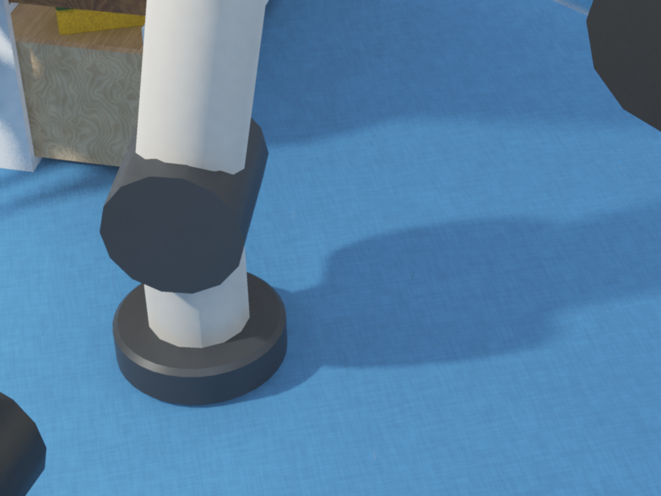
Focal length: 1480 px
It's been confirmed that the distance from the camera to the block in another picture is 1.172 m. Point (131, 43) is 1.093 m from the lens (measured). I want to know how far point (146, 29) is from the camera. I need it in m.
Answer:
0.695 m
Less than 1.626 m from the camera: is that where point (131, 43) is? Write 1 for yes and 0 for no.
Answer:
1
